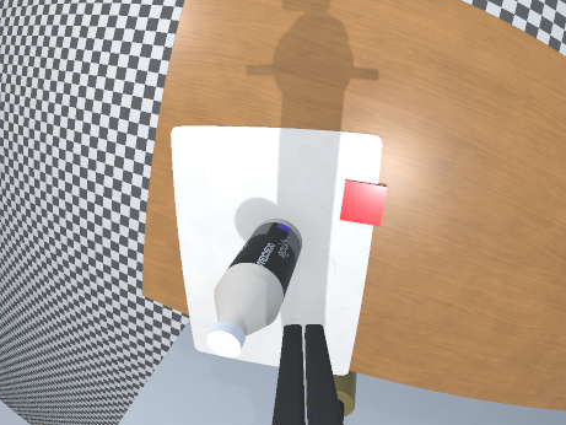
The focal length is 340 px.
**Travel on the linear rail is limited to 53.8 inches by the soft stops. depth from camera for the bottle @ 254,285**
11.9 inches

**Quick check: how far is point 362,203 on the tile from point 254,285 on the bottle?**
7.1 inches

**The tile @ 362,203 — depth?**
16.1 inches

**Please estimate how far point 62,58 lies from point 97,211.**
29.7 inches

